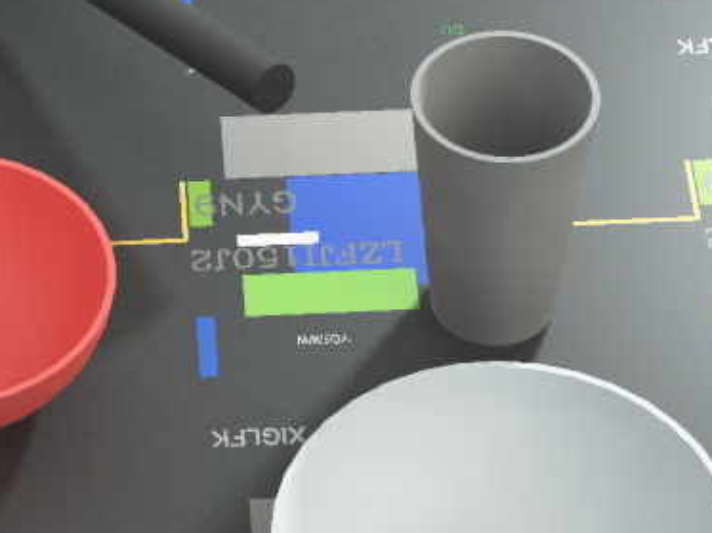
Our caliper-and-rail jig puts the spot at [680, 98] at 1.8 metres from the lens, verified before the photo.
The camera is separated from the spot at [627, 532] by 1.61 metres.
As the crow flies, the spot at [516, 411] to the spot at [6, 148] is 0.29 metres.
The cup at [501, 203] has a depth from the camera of 1.62 metres.
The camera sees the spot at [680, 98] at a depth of 1.8 metres.
